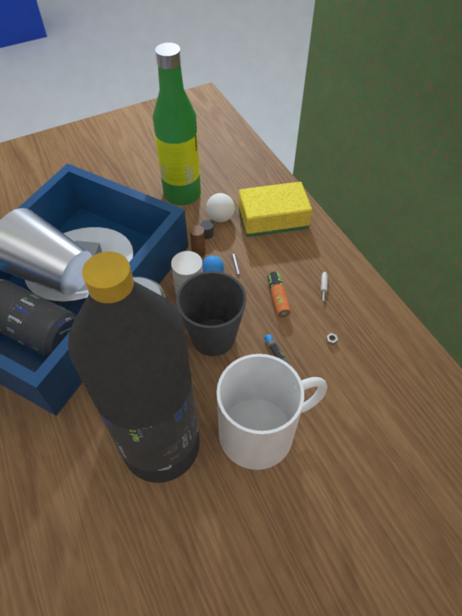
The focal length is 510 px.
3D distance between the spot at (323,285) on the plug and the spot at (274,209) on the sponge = 14 cm
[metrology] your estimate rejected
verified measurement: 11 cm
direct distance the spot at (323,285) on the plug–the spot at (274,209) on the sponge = 11 cm
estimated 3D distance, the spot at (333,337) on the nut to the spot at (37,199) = 36 cm
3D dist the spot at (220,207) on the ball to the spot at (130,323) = 35 cm
